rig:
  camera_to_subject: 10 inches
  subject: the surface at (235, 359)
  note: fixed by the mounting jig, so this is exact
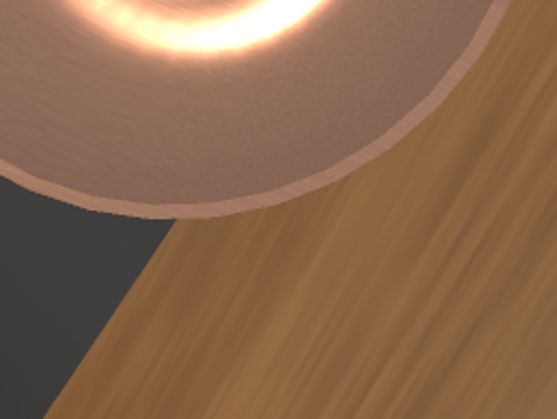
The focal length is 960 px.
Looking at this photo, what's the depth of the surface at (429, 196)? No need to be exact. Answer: 10 inches
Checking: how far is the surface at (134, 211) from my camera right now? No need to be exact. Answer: 8 inches
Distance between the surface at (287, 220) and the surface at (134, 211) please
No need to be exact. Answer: 2 inches
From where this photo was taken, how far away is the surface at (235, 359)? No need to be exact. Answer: 10 inches
